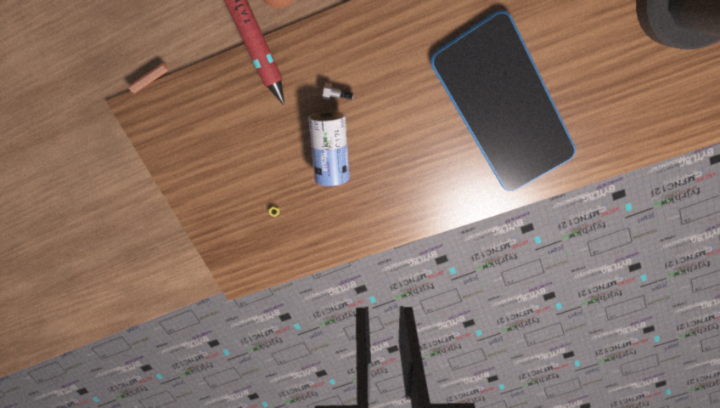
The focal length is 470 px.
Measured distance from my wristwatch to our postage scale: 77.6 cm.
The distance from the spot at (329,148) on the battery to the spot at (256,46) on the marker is 10.4 cm.
